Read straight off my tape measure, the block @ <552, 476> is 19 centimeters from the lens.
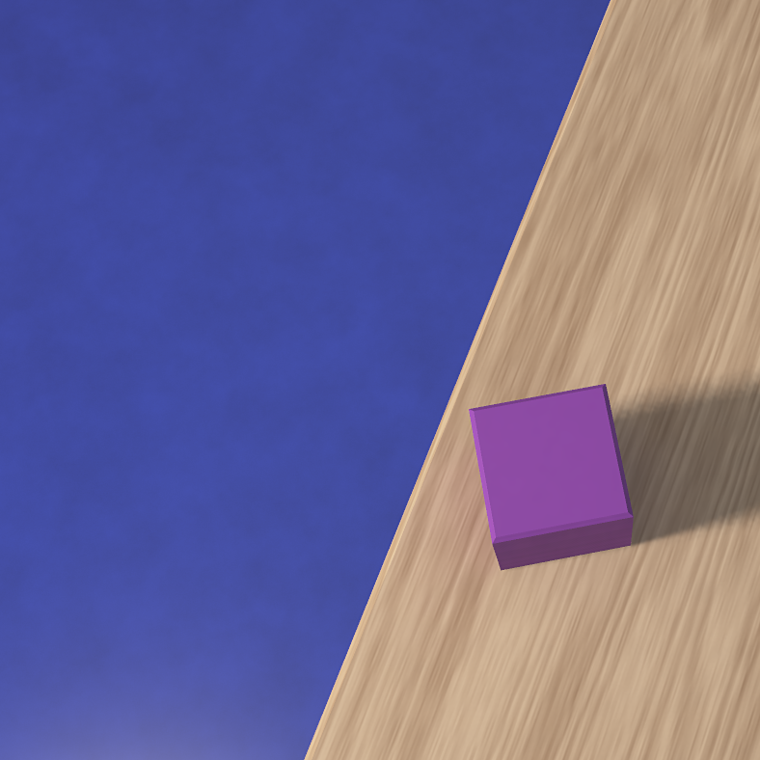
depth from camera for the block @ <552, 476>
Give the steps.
Distance = 19.0 cm (as stated)
Answer: 19.0 cm
